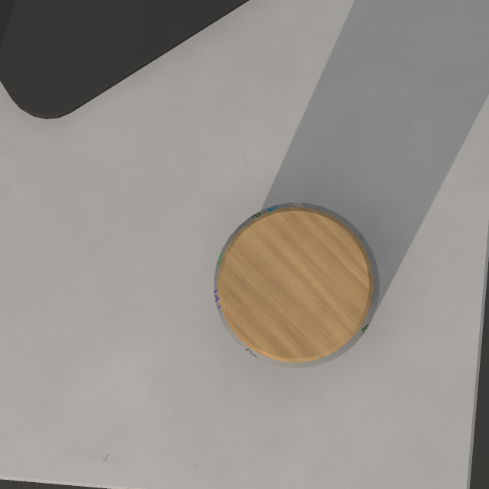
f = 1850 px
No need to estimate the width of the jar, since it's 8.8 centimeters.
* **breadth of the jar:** 8.8 centimeters
